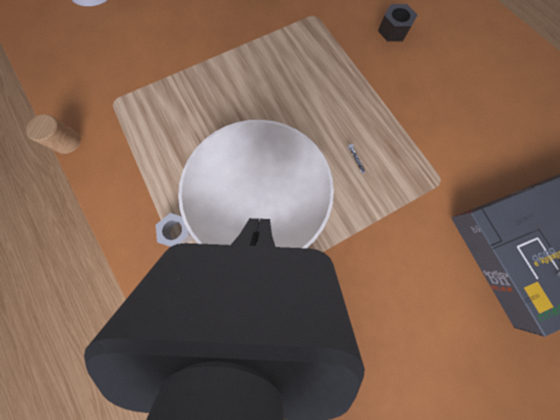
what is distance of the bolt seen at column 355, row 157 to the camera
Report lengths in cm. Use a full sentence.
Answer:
The bolt seen at column 355, row 157 is at a depth of 25.1cm.
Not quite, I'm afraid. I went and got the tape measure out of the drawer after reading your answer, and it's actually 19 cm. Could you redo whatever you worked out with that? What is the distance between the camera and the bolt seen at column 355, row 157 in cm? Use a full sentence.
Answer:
The bolt seen at column 355, row 157 is at a depth of 19cm.
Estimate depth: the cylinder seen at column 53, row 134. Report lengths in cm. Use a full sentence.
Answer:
In camera coordinates, the cylinder seen at column 53, row 134 has a depth of 17.5cm.
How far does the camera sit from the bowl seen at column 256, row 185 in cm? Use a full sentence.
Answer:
The distance between the lens and the bowl seen at column 256, row 185 is 18.5cm.
